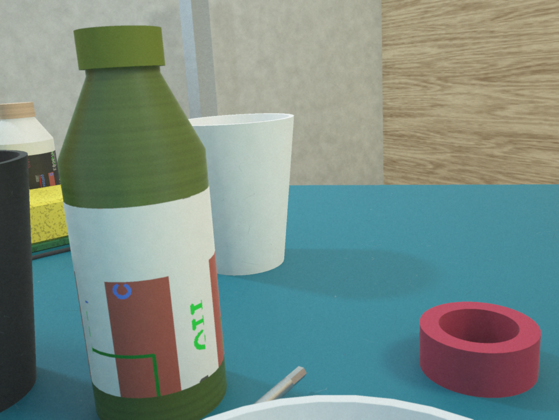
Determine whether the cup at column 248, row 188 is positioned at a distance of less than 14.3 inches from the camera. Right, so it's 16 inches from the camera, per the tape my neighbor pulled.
No.
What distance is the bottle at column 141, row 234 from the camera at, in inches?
~8.8 inches.
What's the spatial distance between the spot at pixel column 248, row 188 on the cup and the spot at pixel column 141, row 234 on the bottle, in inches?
~7.4 inches.
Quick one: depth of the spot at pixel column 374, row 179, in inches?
~167 inches.
